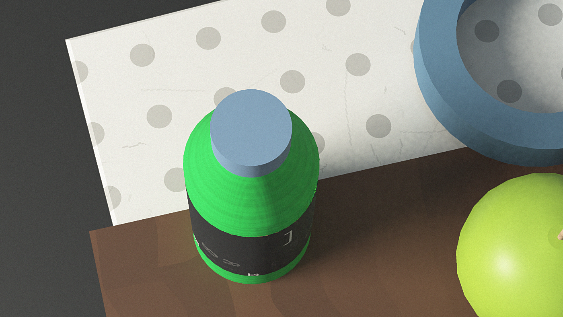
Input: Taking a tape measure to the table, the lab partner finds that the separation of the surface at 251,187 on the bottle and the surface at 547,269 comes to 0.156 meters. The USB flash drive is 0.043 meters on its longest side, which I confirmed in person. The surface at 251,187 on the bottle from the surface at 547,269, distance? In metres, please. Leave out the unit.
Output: 0.156
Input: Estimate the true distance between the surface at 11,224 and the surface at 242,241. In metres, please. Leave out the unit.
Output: 0.912
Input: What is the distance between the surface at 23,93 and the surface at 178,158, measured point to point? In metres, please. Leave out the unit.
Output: 0.851
